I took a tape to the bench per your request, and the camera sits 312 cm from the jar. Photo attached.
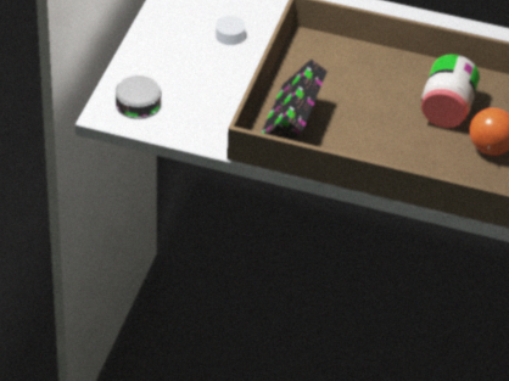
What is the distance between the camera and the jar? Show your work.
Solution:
Depth = 312.0 cm (from the question)
Answer: 312.0 cm
